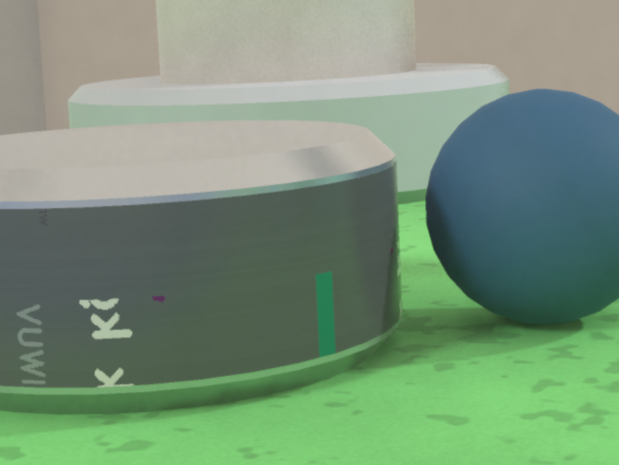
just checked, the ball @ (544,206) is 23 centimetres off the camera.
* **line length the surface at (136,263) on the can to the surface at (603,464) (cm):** 7
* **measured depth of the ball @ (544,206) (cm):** 23
